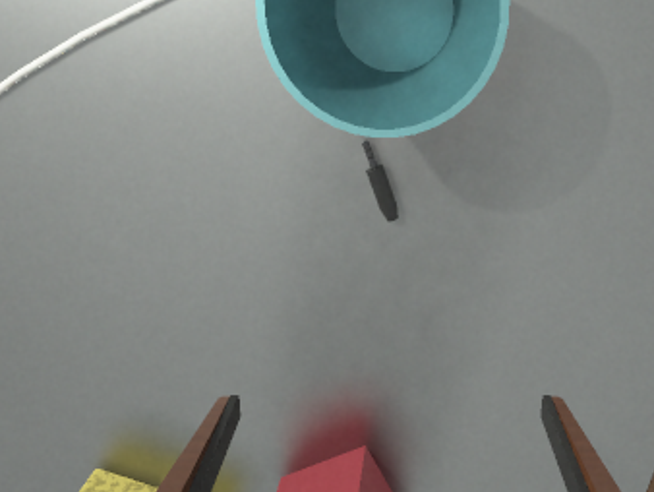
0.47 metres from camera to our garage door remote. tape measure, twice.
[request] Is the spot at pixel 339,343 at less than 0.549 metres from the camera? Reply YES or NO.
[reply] YES
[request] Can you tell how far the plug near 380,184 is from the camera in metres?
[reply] Around 0.304 metres.
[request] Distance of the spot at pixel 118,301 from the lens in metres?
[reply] Close to 0.359 metres.
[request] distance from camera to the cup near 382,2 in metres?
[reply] Close to 0.279 metres.
